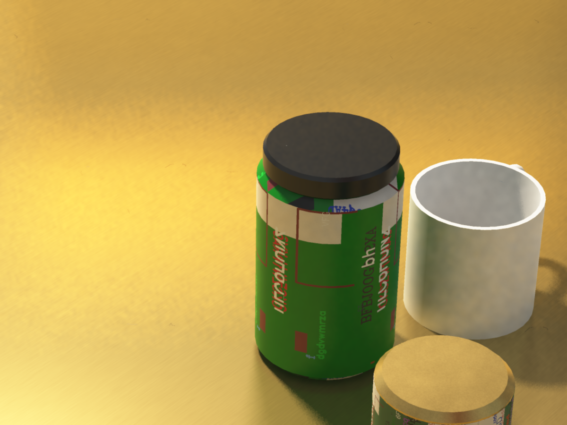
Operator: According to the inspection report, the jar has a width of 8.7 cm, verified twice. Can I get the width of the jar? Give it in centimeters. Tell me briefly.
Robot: The stated value is 8.7 cm.
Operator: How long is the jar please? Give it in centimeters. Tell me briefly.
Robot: 16.4 cm end to end.
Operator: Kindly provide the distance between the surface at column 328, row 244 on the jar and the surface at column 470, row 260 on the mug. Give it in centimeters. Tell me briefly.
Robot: 11.3 cm
